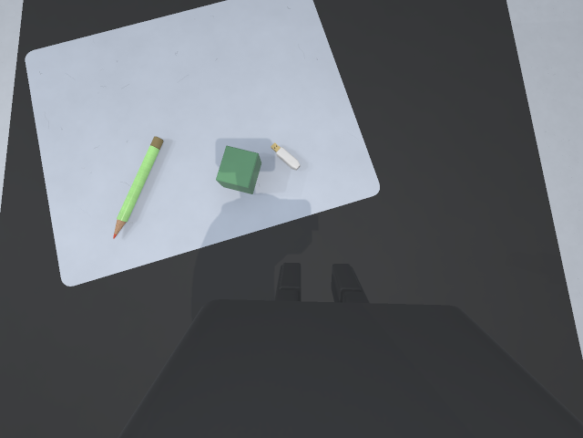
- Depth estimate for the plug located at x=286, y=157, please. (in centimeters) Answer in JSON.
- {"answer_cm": 31.9}
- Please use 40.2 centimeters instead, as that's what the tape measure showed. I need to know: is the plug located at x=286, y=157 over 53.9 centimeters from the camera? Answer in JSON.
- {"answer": false}
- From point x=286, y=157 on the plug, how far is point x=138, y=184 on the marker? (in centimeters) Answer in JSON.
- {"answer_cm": 25.2}
